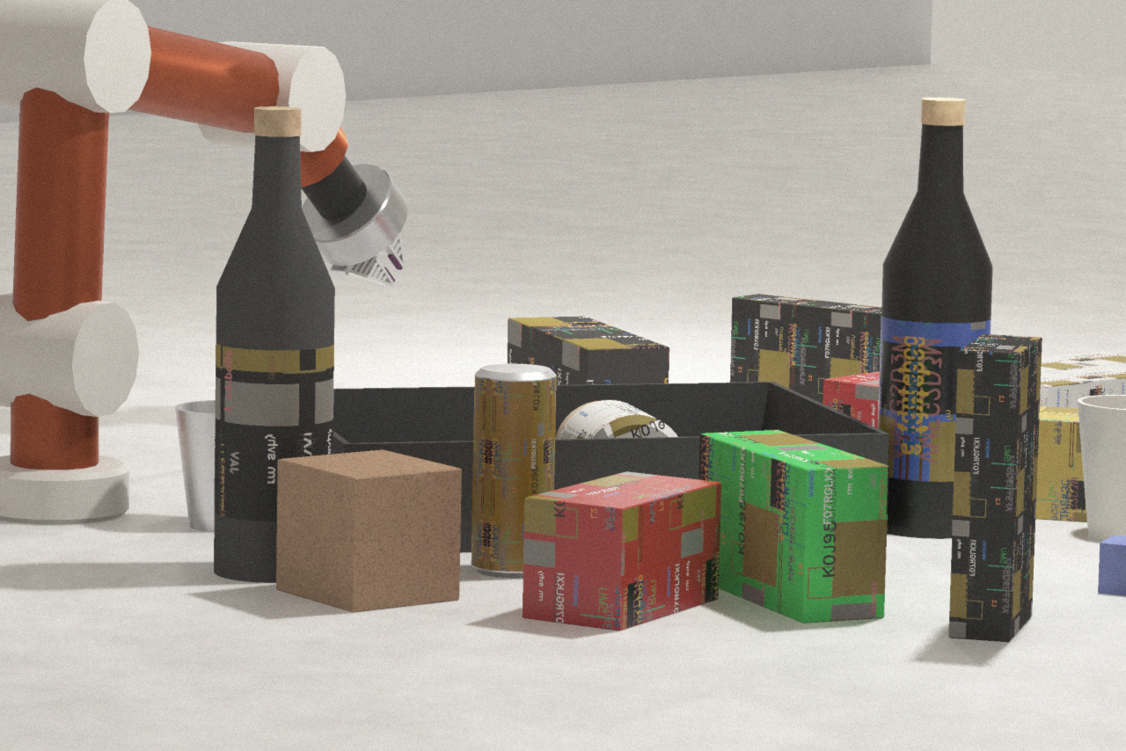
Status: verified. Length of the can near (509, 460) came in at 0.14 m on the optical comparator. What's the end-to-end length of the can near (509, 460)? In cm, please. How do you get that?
Physical size ≈ 14.0 cm (given)
Answer: 14.0 cm
